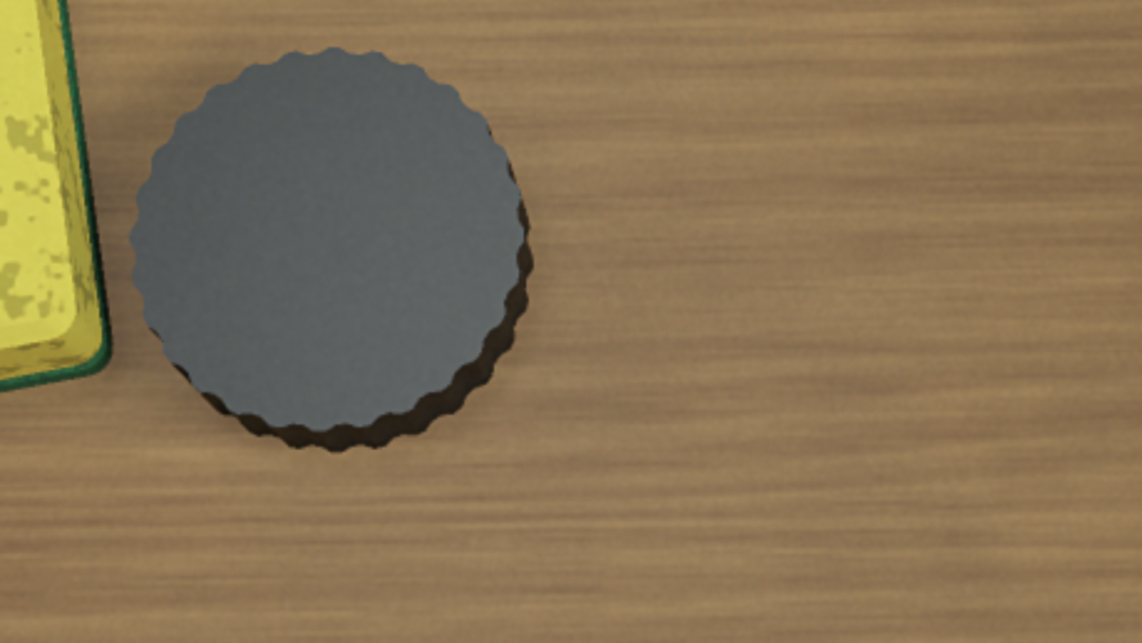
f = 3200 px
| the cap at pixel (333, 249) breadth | 46 mm |
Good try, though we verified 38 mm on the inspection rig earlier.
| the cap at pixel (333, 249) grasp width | 38 mm |
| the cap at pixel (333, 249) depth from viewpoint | 311 mm |
